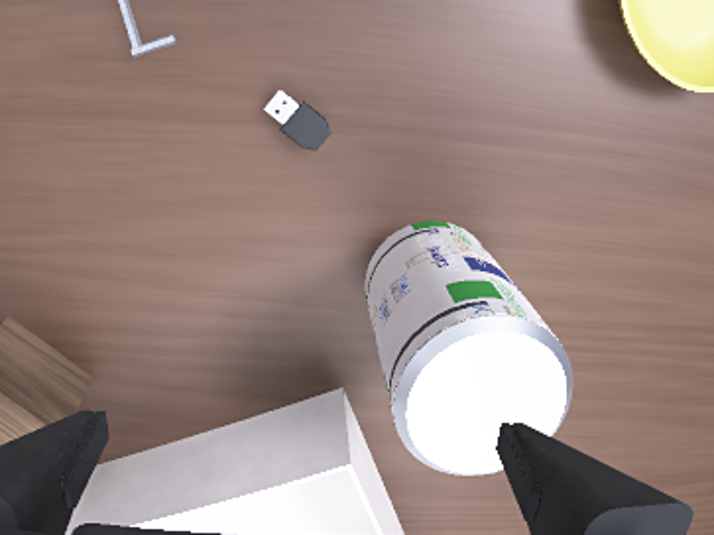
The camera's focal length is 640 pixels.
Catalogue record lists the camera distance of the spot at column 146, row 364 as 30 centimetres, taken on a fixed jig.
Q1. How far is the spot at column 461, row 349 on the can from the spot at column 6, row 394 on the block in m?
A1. It comes to 0.192 m.

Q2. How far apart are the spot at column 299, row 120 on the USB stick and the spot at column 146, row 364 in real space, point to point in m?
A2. 0.14 m

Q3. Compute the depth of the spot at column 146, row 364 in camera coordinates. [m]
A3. Depth: 0.3 m.

